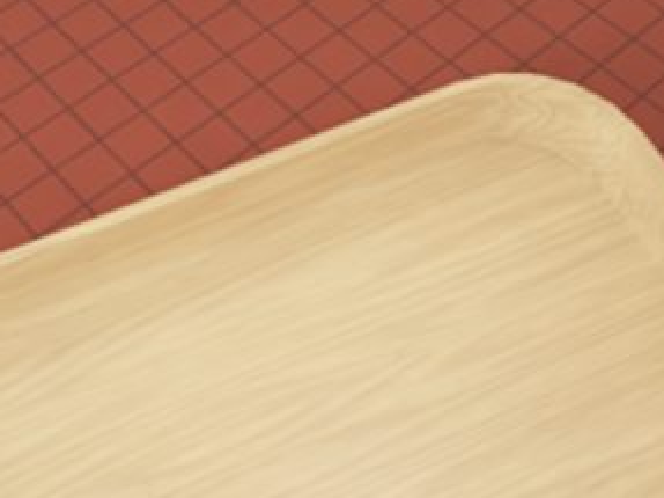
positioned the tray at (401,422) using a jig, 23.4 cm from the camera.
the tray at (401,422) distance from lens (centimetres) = 23.4
